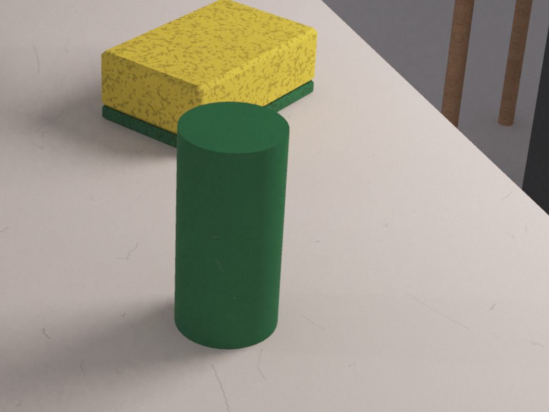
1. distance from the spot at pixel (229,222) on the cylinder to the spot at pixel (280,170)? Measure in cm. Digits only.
2.3
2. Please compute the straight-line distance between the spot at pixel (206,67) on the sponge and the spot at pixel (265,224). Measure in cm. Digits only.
15.2
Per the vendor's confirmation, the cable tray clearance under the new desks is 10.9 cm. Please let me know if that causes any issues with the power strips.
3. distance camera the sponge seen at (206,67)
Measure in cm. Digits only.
56.7
